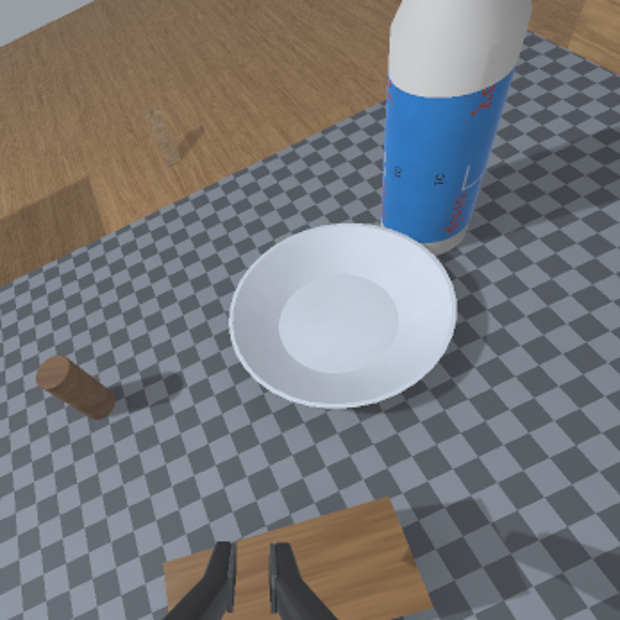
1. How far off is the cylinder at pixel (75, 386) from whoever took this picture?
25.5cm
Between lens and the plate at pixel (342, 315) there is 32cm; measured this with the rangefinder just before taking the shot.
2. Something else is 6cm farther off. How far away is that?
38cm
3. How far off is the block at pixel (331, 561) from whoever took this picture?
18.1cm
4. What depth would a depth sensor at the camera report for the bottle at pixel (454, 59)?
23.4cm
